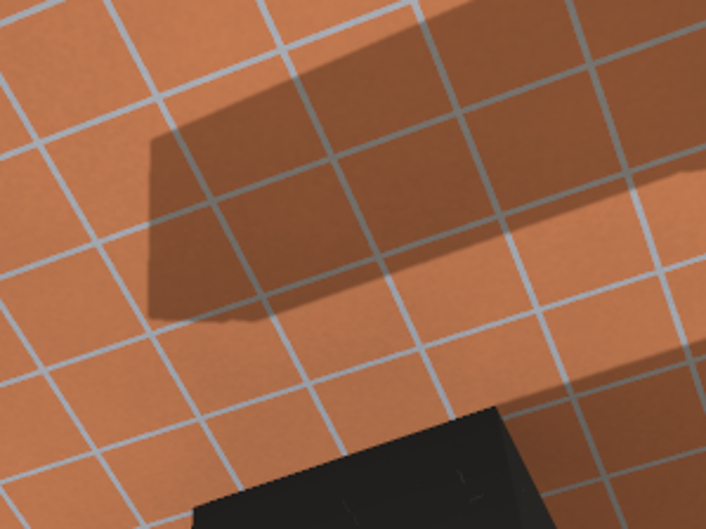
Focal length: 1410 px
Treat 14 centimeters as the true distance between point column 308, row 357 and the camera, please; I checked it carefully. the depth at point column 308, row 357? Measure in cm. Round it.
14 centimeters.

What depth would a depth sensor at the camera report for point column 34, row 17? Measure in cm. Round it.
12 centimeters.

